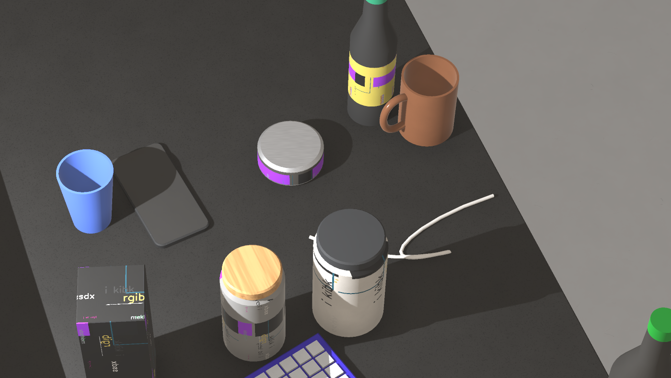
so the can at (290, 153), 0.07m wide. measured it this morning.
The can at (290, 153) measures 0.07m across.
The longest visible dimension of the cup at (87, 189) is 0.09m.
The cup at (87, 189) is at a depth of 1.74m.
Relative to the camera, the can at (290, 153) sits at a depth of 1.76m.
